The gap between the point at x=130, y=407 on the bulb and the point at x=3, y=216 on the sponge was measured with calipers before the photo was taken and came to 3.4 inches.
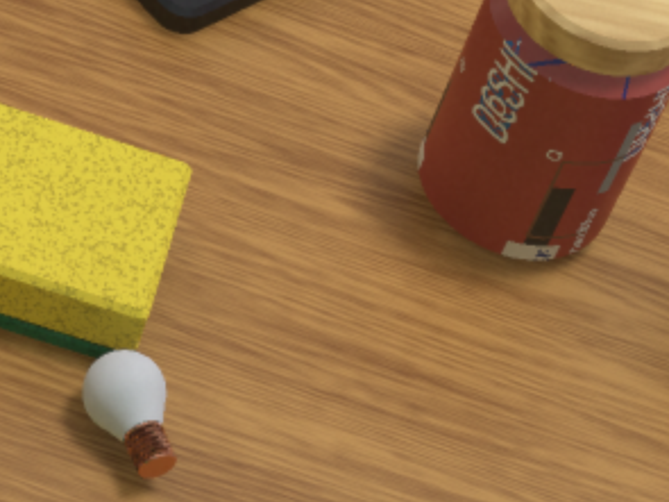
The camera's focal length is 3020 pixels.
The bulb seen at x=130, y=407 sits 41.6 inches from the camera.
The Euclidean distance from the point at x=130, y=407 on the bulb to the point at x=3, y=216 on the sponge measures 3.4 inches.
